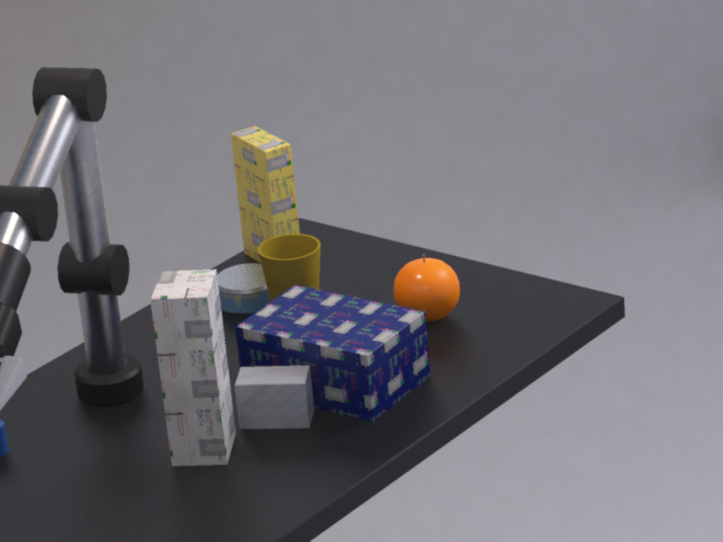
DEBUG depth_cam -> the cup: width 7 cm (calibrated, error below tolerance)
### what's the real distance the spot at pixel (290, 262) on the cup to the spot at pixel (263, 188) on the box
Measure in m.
0.19 m

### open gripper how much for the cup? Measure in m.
0.07 m

